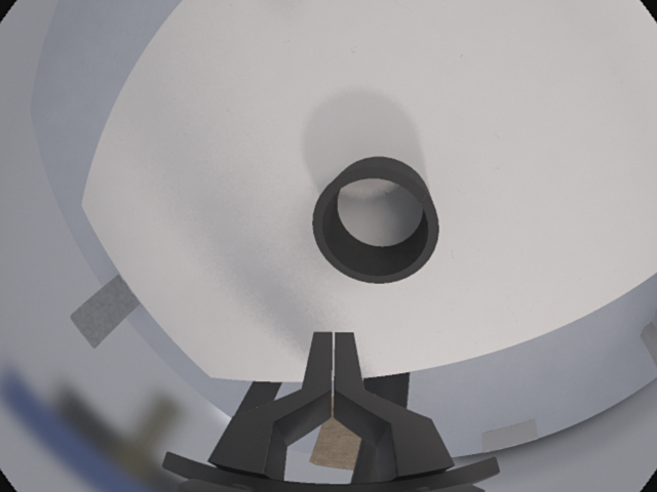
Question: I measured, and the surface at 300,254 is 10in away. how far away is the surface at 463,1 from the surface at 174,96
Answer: Straight line: 11.4in.

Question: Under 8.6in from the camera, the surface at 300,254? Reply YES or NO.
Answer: NO

